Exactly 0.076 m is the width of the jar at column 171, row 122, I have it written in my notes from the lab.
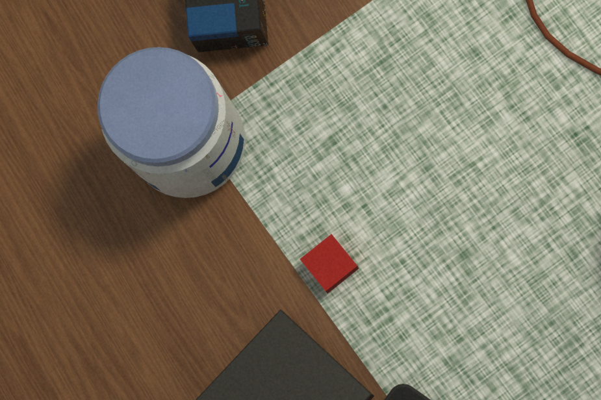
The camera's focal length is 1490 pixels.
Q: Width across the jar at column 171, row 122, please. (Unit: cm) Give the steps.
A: Actual size ≈ 7.6 cm (as stated)
There's nothing to calculate: the width is 7.6 cm.
